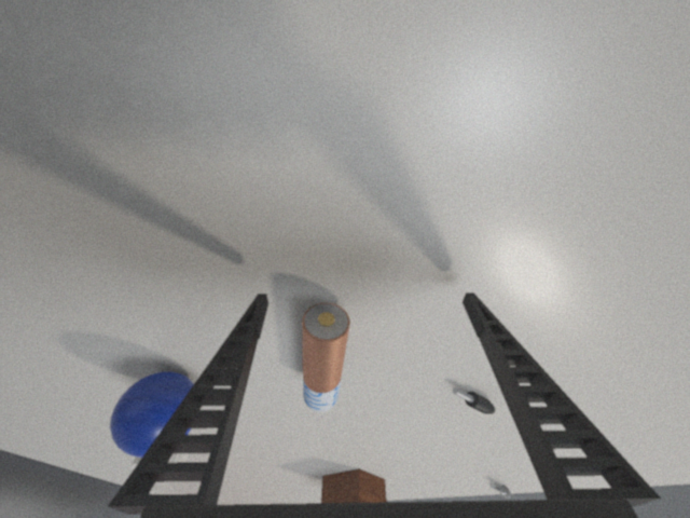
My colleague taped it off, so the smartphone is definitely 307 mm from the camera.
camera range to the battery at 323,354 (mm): 121
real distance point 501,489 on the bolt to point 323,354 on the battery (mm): 354
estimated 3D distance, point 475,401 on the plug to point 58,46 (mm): 237
